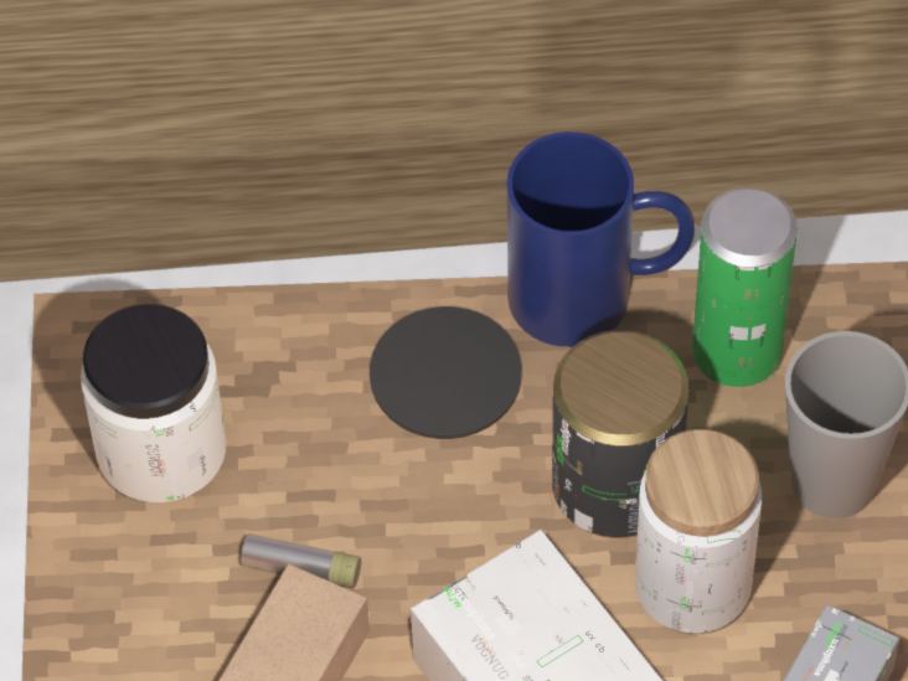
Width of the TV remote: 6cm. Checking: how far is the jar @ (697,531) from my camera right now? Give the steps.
True size ≈ 6.4 cm
Endpoints: (637, 527), (756, 534)
Apparent size = √((756 - 637)² + (534 - 527)²) = 119 px
Focal length ≈ 3490 px
Distance = focal length · true size / apparent size = 3490 · 6.4 / 119 = 187.7 cm
